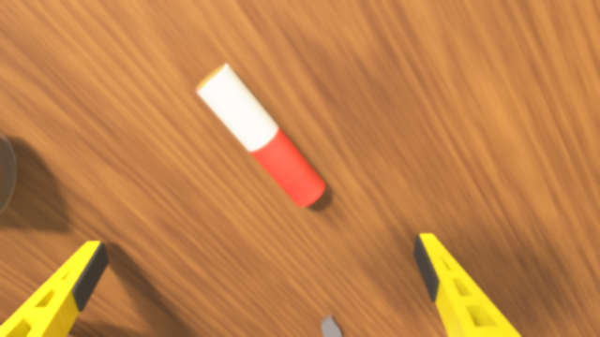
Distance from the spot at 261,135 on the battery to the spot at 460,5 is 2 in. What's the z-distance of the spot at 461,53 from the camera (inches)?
approximately 3.8 in

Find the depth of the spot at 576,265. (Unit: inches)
approximately 5 in

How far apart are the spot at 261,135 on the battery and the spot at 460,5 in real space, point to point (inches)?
2 in

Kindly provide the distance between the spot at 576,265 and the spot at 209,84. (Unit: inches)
approximately 4.6 in

